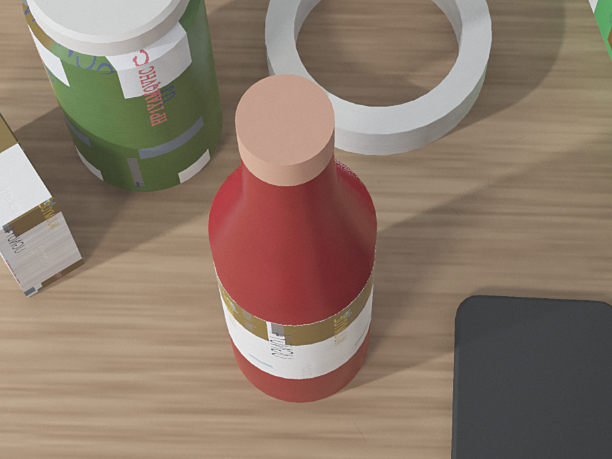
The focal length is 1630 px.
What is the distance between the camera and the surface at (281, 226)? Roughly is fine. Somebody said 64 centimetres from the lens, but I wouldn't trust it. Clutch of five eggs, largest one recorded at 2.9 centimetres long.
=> The surface at (281, 226) sits about 53 centimetres away.
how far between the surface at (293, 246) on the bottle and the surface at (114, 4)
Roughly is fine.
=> About 12 centimetres apart.
